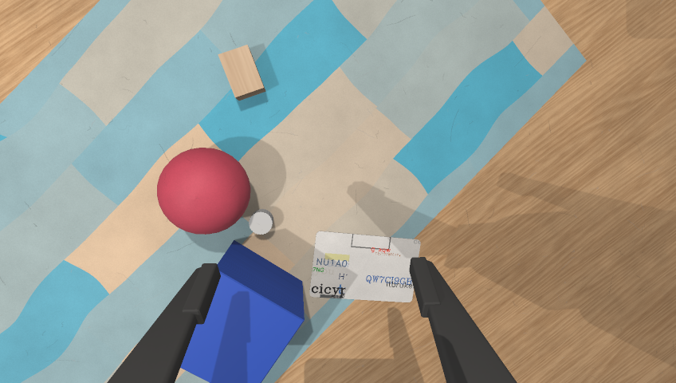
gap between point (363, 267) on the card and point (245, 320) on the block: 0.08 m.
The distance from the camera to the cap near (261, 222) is 0.185 m.
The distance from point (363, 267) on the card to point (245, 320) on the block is 0.08 m.
